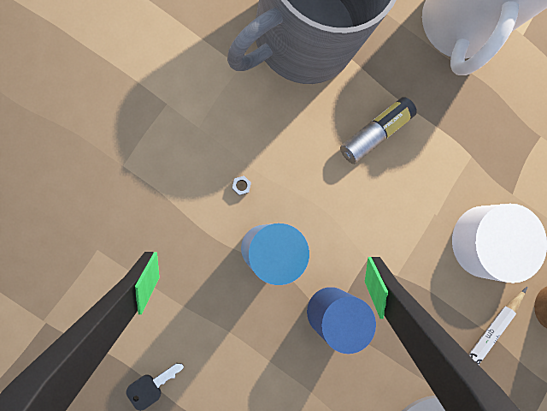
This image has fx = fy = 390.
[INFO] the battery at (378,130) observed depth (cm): 29.5
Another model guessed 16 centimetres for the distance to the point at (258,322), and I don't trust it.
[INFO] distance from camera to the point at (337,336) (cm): 25.5
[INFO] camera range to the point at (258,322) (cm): 29.2
